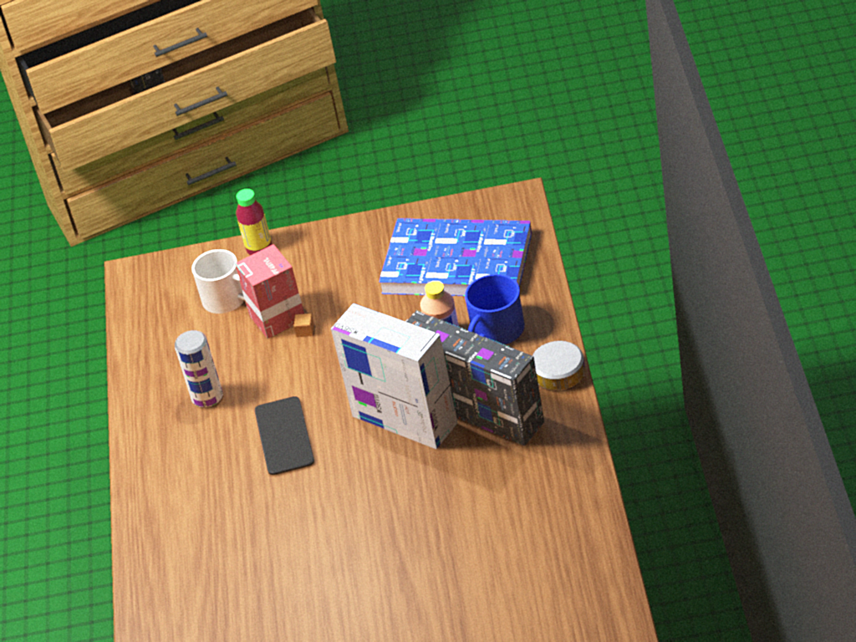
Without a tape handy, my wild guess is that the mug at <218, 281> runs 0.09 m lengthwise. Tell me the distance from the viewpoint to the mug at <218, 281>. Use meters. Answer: Approximately 3.8 m.
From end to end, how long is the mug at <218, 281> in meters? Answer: Approximately 0.11 m.
